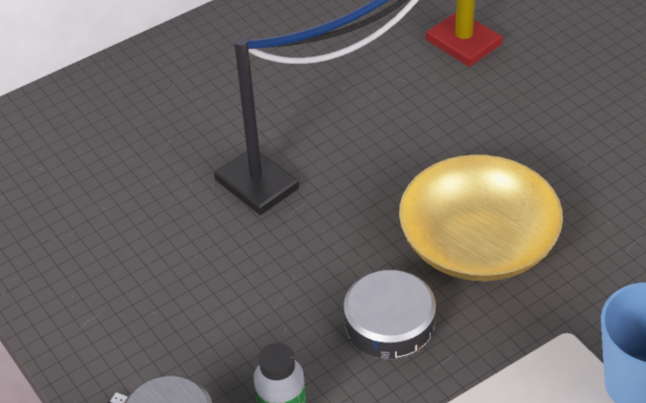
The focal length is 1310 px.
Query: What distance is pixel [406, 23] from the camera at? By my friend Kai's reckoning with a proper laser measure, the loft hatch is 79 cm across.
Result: 153.4 cm from the camera.
